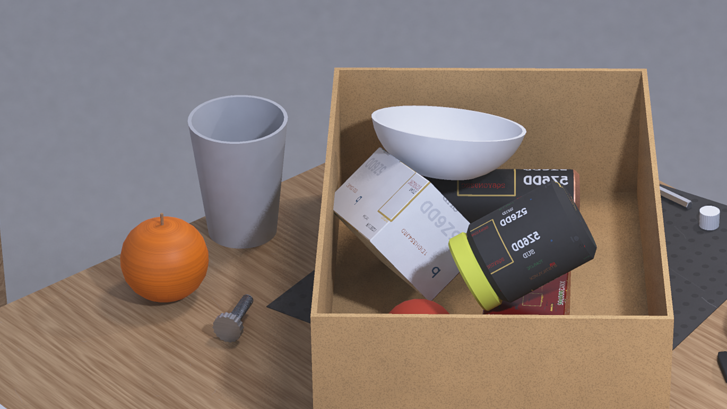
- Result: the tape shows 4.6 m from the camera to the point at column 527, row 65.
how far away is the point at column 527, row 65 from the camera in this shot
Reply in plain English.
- It's 4.6 m, as stated.
